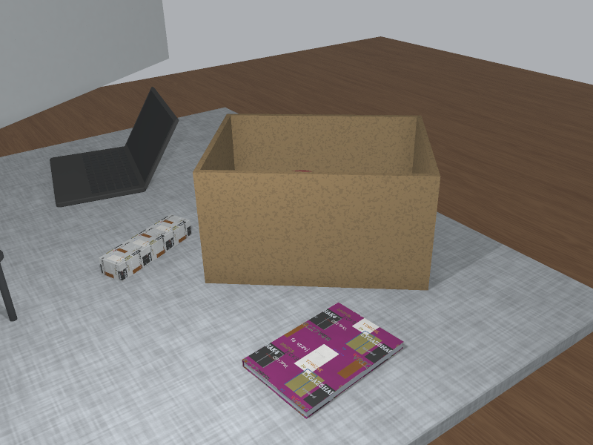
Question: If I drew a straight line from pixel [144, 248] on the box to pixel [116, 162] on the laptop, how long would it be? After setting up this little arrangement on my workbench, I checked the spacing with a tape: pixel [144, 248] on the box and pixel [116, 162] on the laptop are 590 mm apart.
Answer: 590 mm

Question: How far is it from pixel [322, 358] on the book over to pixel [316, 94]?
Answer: 4955 mm

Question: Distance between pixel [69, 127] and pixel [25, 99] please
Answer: 596 mm

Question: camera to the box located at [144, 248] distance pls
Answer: 1284 mm

